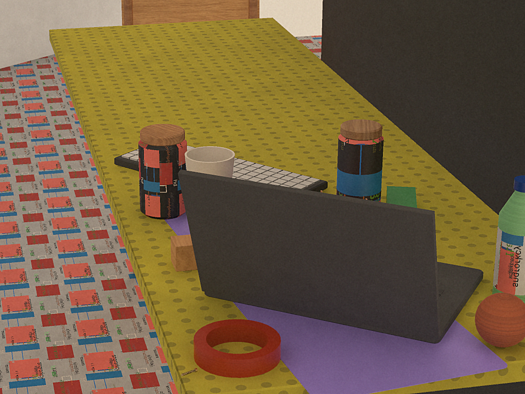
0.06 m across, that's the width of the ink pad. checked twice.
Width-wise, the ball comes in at 0.07 m.
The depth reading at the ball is 1.49 m.
